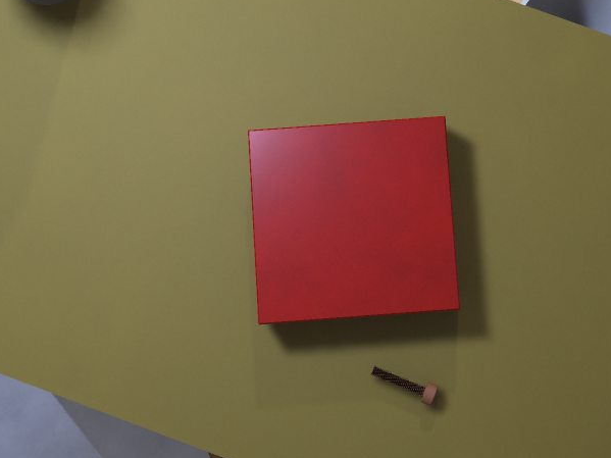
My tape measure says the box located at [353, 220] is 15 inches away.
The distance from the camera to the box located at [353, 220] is 15 inches.
